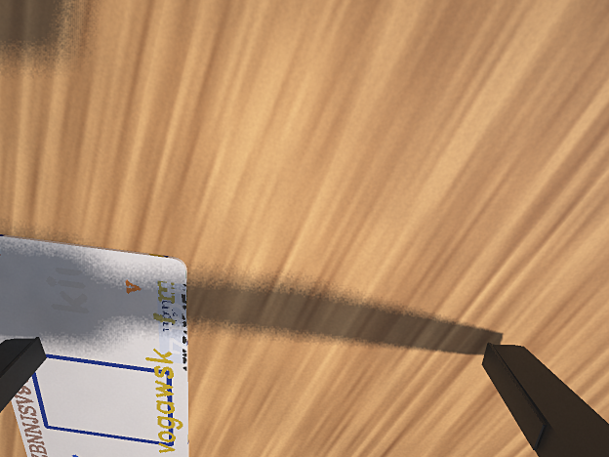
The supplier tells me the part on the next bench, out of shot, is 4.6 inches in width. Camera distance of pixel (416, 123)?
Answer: Around 2.8 inches
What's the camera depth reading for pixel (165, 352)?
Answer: Around 3.8 inches
